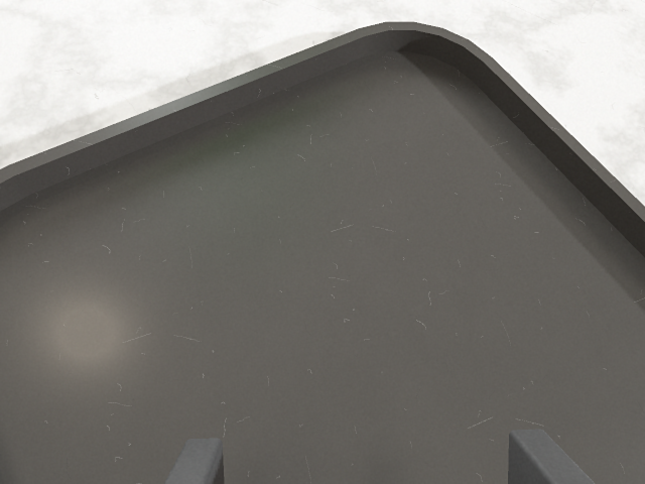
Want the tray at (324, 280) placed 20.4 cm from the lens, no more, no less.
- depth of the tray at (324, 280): 20.2 cm
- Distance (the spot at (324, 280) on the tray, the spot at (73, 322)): 10.5 cm
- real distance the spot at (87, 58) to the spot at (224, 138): 9.6 cm
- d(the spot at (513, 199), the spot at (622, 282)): 6.1 cm
